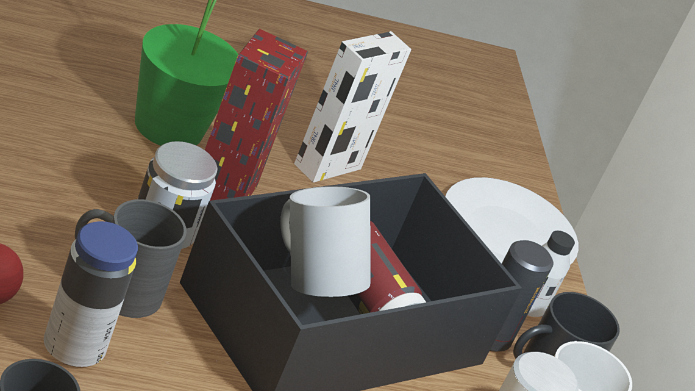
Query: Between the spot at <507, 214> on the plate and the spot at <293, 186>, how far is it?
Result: I'd say 0.29 metres.
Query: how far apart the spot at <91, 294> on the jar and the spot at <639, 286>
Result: Roughly 1.1 metres.
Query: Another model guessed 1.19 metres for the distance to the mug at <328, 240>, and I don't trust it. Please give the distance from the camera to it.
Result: Close to 1.79 metres.
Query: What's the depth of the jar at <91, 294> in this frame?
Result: Roughly 1.68 metres from the viewpoint.
